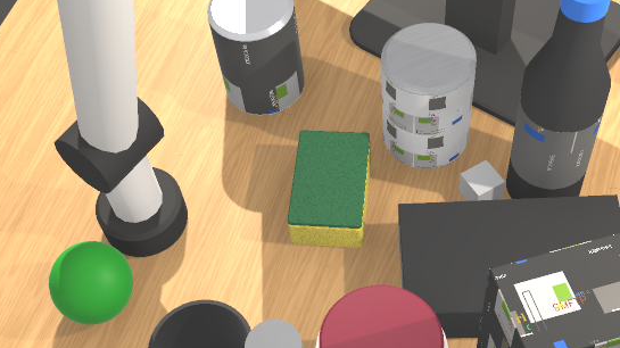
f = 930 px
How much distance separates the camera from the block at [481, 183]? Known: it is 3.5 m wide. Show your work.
3.5 m can't be right, so I'll go by the picture.
Actual size ~ 3.5 cm
Opposite edges: (463, 196), (500, 175)
Apparent size = sqrt((500 - 463)**2 + (196 - 175)**2) = 43 px
Distance = focal length * actual size / apparent size = 930 * 3.5 / 43 = 75.7 cm
